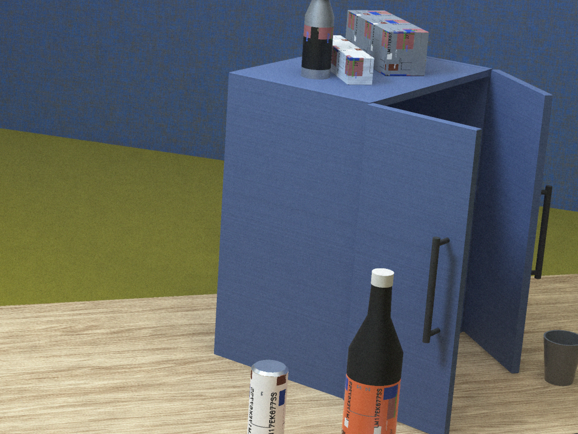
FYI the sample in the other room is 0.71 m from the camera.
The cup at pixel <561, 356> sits 2.35 m from the camera.
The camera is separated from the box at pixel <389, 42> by 2.3 m.
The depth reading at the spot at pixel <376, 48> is 2.35 m.
